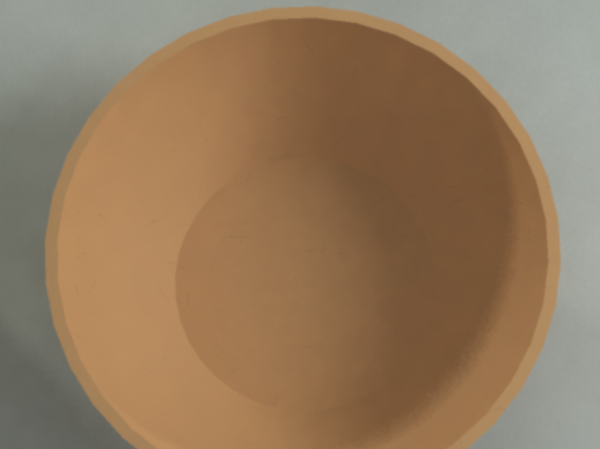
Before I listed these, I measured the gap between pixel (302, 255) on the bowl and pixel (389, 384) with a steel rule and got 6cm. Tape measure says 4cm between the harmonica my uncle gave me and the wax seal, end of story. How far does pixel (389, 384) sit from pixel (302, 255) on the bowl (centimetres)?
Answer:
6 cm
